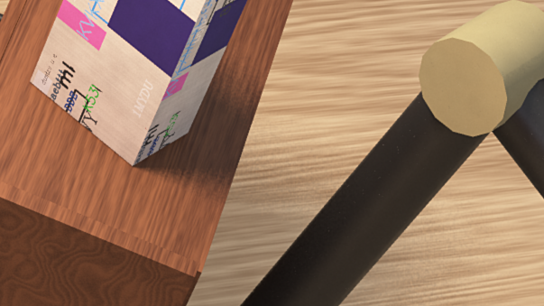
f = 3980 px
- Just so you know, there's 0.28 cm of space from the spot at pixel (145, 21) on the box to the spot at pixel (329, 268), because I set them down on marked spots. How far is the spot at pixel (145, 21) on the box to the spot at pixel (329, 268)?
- Roughly 0.28 m. The 0.28 cm figure must have the wrong number or unit.
